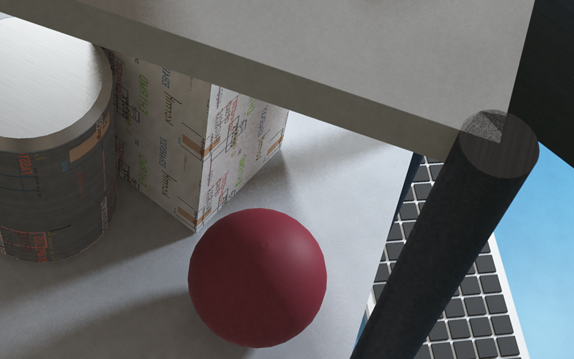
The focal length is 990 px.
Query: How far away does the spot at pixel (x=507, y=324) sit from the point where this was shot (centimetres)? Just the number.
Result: 83.3
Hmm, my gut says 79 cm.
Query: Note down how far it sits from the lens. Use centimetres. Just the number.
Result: 83.3
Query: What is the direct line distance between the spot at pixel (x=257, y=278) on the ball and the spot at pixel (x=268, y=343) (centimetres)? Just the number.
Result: 3.8
